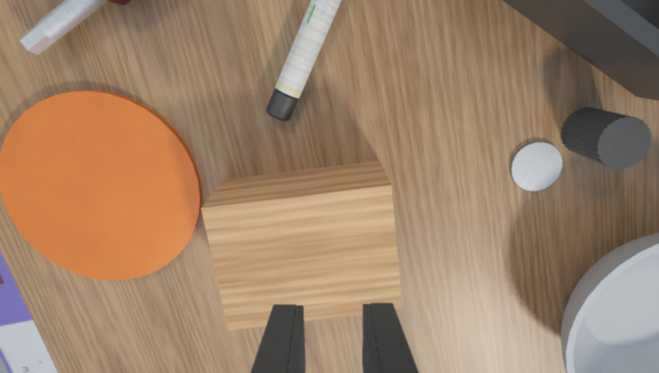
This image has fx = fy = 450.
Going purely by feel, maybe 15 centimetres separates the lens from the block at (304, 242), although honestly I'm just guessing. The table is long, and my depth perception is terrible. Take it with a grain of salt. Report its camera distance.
16 centimetres

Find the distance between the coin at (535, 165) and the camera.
19 centimetres

